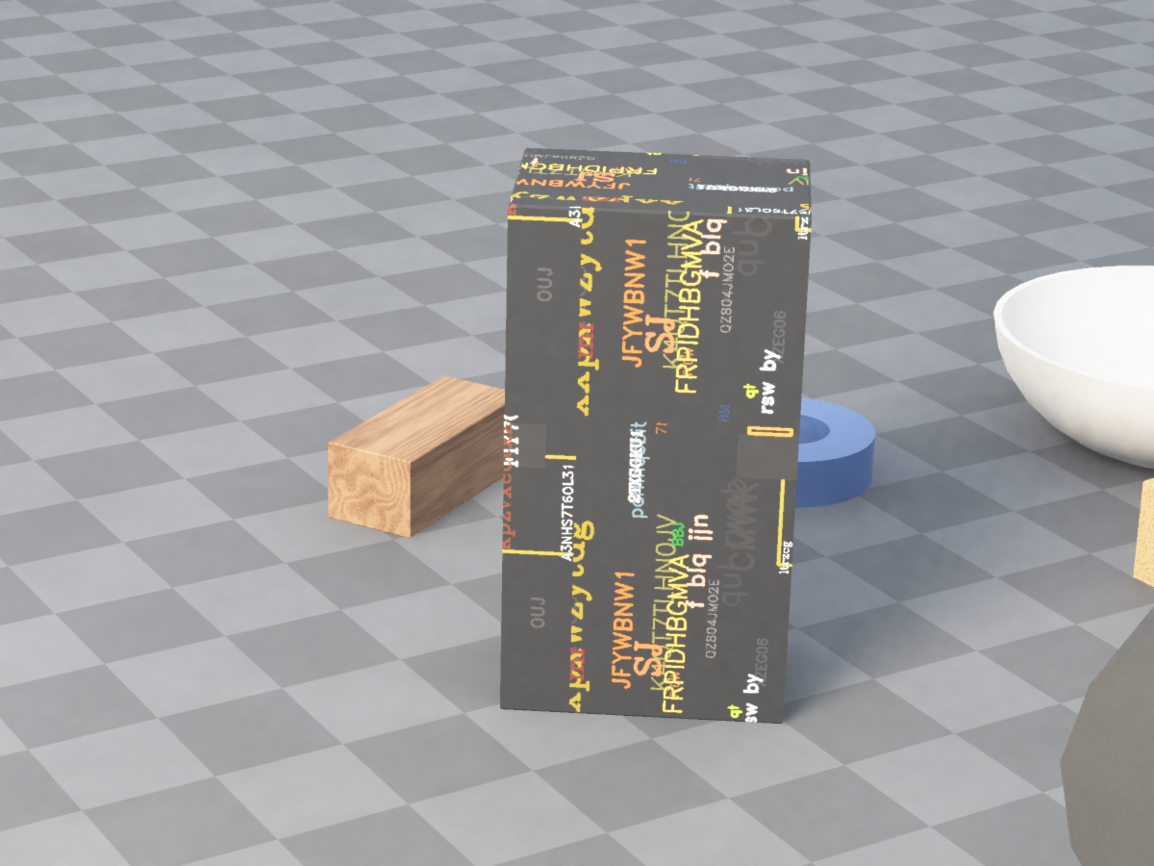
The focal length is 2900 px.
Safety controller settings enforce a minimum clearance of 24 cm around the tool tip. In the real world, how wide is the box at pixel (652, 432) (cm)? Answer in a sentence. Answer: I'd say 9.2 cm.
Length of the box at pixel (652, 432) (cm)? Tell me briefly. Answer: Maybe 18.2 cm.
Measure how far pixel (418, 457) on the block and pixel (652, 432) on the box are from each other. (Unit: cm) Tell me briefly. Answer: 17.8 cm or so.
